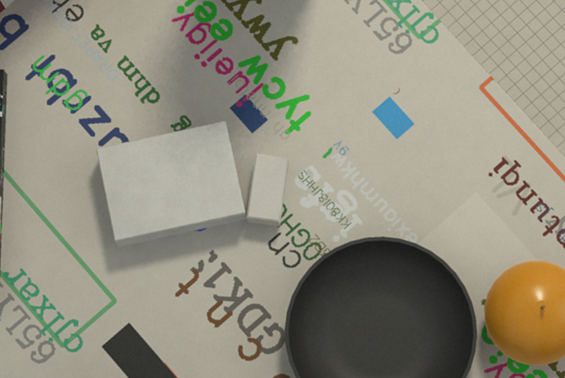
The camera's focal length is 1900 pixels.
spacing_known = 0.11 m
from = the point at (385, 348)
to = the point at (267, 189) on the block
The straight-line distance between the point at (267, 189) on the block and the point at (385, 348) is 0.11 m.
